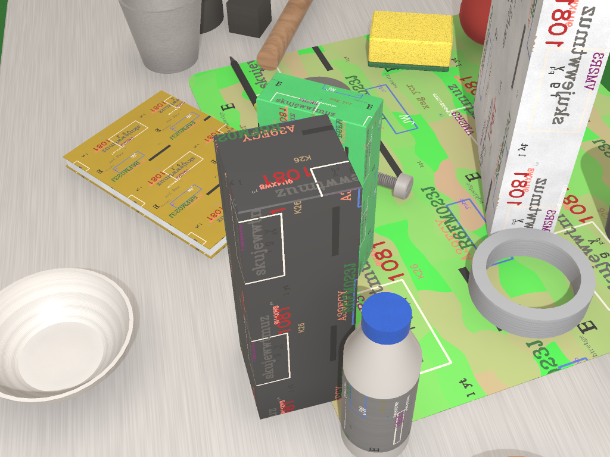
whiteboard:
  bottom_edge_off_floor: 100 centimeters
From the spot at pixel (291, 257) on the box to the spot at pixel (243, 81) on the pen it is 43 centimeters.
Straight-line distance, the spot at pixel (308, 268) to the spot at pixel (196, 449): 18 centimeters.
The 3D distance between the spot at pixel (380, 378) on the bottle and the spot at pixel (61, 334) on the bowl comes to 29 centimeters.
